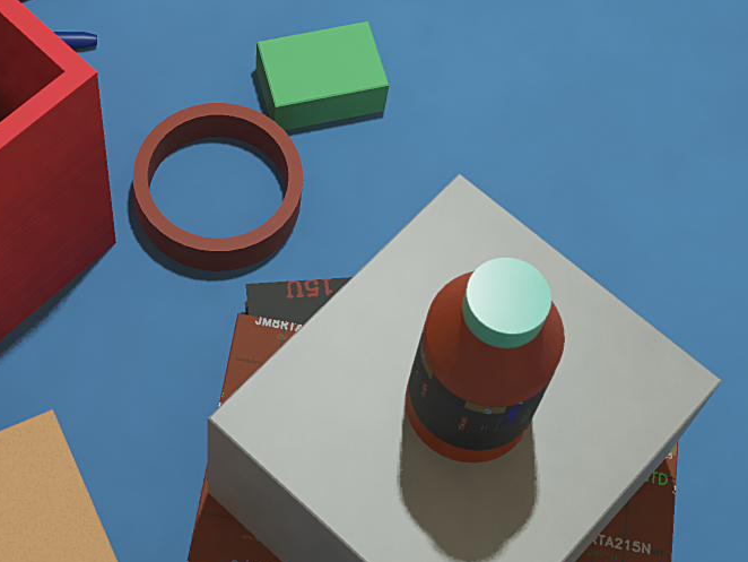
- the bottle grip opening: 2 inches
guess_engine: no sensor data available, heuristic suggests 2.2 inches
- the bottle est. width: 2 inches
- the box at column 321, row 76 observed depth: 35.3 inches
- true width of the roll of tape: 3.5 inches
